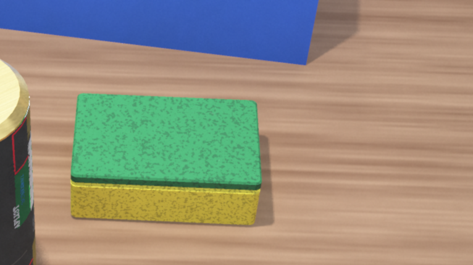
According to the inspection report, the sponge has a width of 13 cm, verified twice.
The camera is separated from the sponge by 80.2 cm.
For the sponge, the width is 13 cm.
